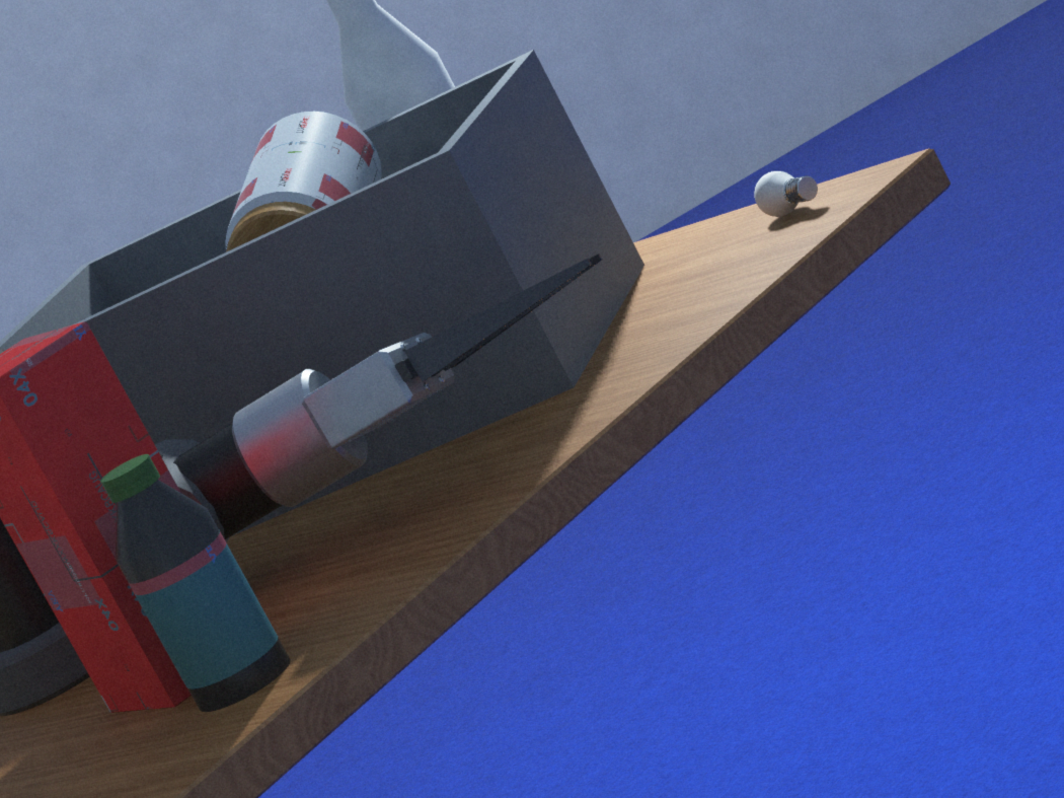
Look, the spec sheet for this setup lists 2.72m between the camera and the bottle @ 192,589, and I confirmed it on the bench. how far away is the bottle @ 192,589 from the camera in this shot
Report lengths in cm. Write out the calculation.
Distance = 272.0 cm (given)
Answer: 272.0 cm
